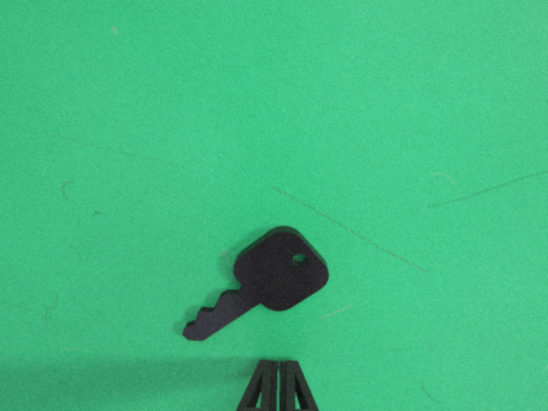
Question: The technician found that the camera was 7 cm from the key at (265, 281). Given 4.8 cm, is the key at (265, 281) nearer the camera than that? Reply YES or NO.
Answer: NO

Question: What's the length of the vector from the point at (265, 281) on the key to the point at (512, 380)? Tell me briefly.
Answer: From the point at (265, 281) on the key to the point at (512, 380) it is 6.1 cm.

